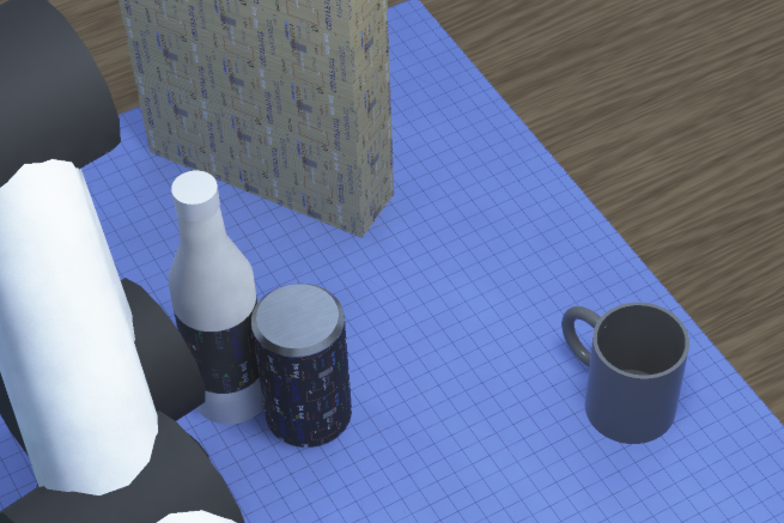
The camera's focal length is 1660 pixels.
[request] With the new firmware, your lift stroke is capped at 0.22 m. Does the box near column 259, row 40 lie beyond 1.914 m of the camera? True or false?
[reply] False.
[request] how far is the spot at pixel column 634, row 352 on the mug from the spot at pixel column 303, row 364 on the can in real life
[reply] Around 0.268 m.
